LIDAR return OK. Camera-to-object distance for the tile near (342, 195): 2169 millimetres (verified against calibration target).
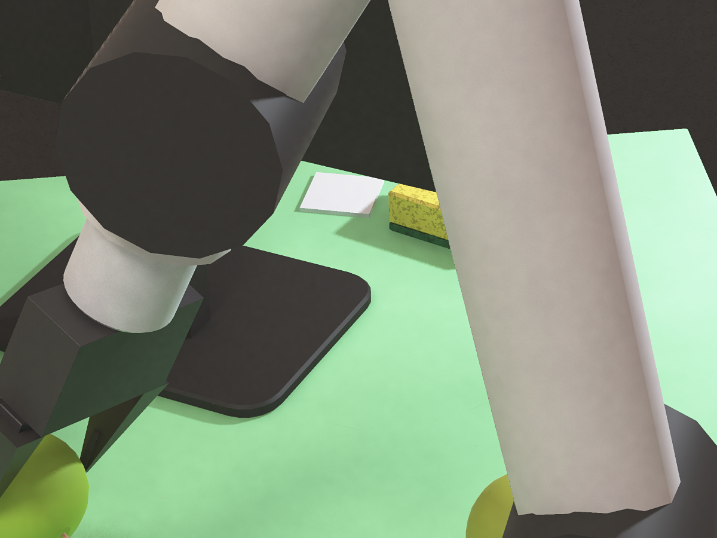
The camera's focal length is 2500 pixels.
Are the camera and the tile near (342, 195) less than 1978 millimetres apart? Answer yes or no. no
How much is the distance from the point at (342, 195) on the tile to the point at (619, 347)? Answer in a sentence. The straight-line distance between the point at (342, 195) on the tile and the point at (619, 347) is 797 millimetres.
